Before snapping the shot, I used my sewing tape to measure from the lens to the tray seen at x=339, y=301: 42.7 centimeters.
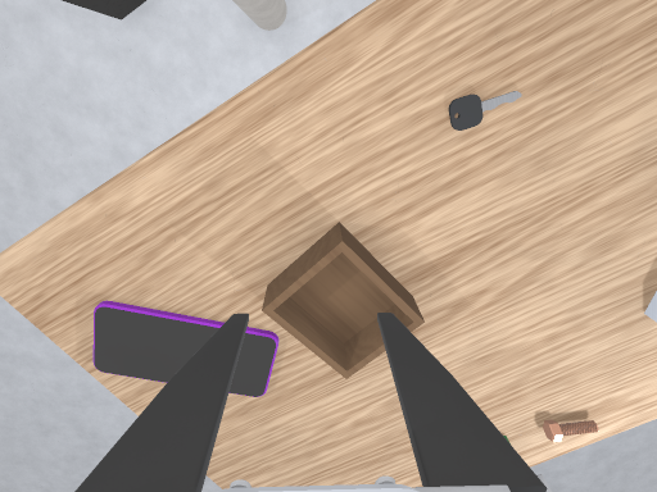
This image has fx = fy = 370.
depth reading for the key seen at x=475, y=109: 34.5 centimeters
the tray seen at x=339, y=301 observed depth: 42.7 centimeters
